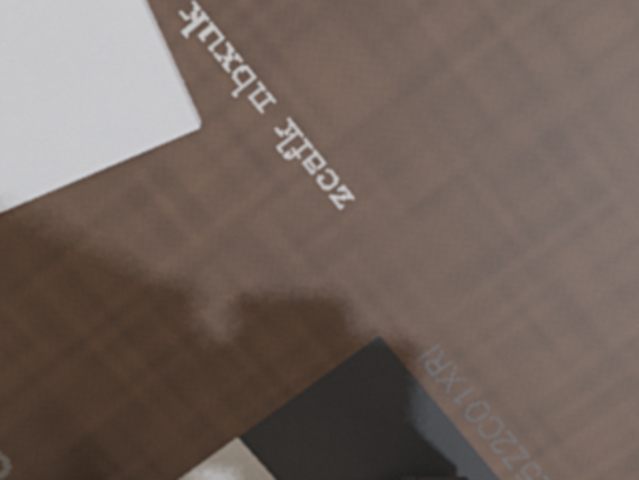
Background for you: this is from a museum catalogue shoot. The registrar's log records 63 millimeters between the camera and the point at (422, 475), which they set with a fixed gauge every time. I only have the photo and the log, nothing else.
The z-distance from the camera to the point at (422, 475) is 63 millimeters.
